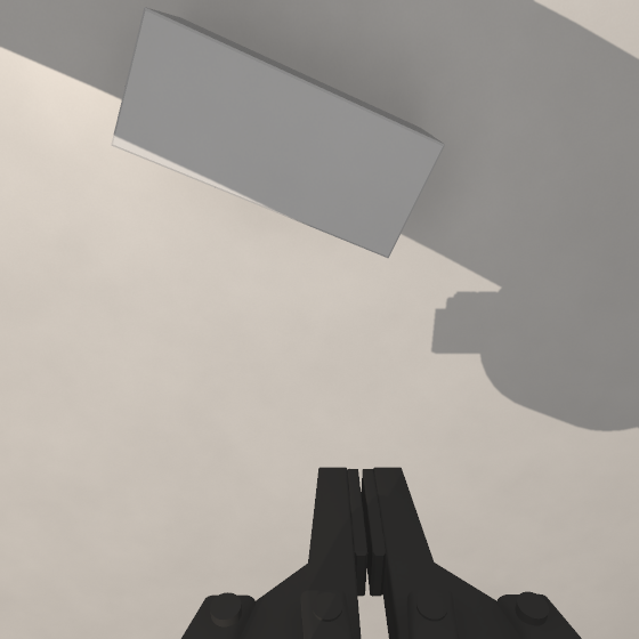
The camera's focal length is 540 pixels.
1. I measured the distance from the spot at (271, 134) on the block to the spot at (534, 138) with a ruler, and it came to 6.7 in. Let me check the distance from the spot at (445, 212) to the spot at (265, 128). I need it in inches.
5.6 in
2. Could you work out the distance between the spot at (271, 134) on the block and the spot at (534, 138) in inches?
6.7 in
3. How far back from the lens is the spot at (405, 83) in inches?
12.3 in
